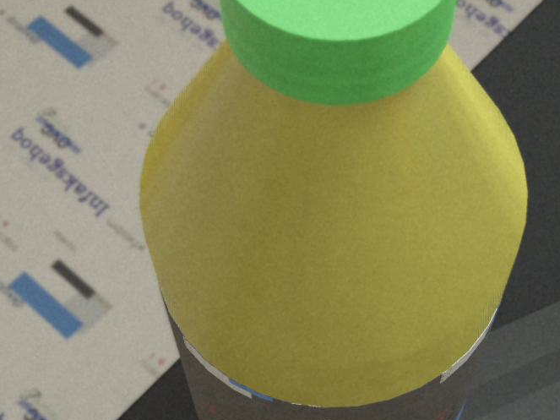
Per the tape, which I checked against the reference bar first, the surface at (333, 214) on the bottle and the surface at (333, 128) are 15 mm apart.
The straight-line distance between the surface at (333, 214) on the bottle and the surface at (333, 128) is 15 mm.
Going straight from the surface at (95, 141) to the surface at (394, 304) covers 1349 mm.
